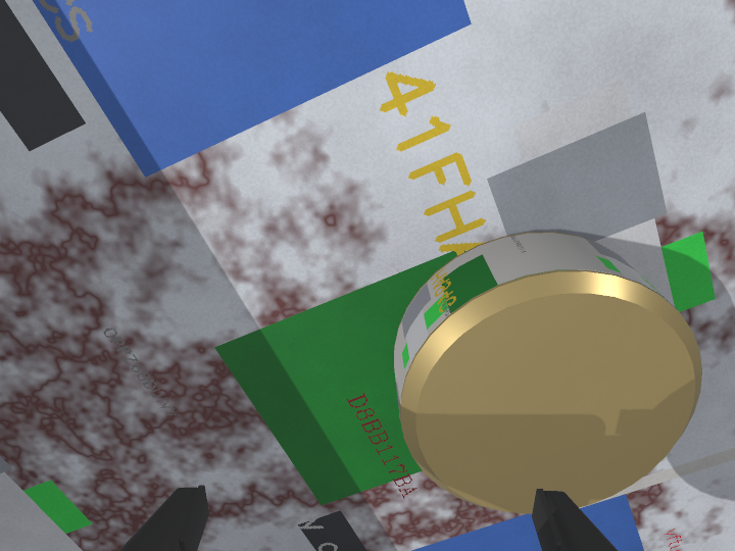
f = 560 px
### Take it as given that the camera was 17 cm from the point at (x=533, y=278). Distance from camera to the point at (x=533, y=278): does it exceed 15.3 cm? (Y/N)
Y

